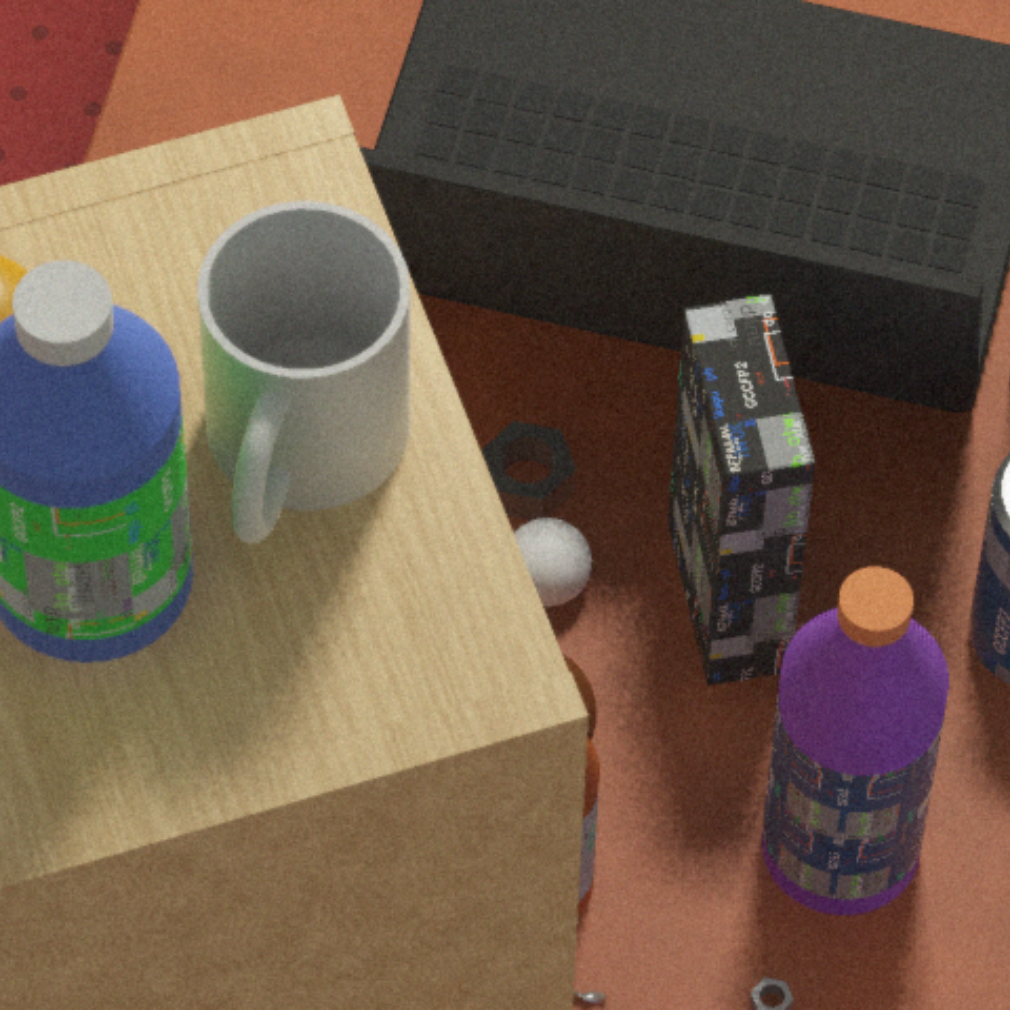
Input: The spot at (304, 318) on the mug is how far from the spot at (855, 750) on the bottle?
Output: approximately 0.49 m
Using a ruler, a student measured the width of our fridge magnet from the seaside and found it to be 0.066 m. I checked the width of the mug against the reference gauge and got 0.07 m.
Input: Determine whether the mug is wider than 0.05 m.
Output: yes
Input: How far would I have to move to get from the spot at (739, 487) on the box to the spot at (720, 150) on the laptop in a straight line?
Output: approximately 0.34 m
